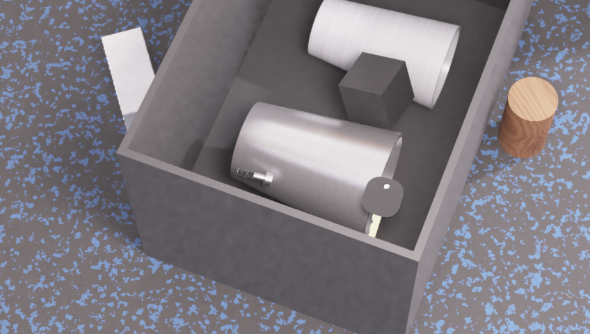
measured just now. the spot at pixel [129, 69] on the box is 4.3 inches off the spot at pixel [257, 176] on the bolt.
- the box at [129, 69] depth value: 30.2 inches
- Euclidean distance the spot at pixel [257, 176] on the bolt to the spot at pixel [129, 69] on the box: 4.3 inches
